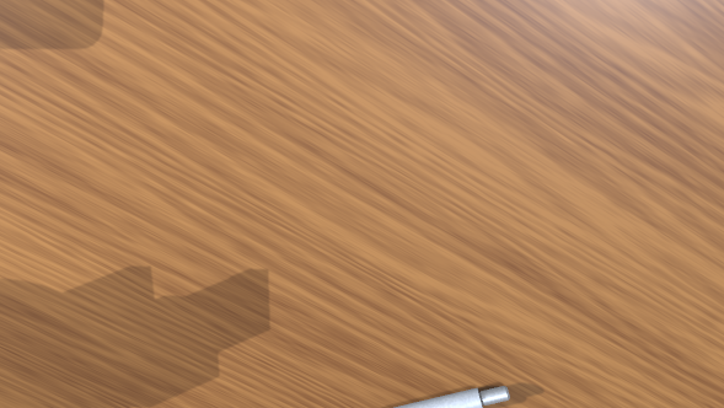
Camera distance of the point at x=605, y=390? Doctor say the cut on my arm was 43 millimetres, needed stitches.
264 millimetres

